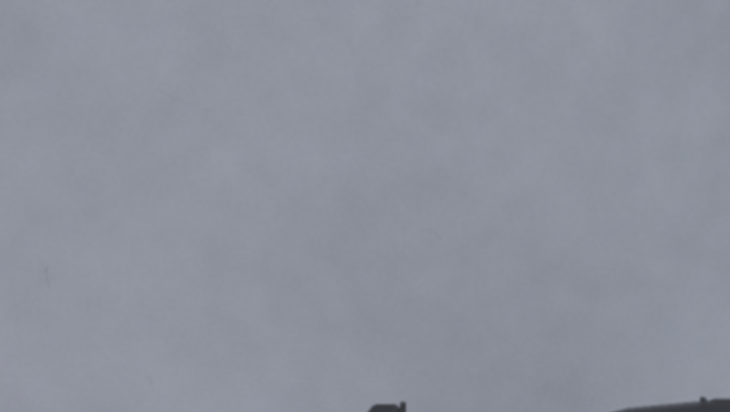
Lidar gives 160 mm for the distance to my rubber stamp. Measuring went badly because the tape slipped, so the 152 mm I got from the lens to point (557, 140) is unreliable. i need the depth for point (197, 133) About 178 mm.
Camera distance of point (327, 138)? Looks like 179 mm.
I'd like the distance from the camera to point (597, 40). 175 mm, roughly.
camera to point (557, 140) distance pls Maybe 179 mm.
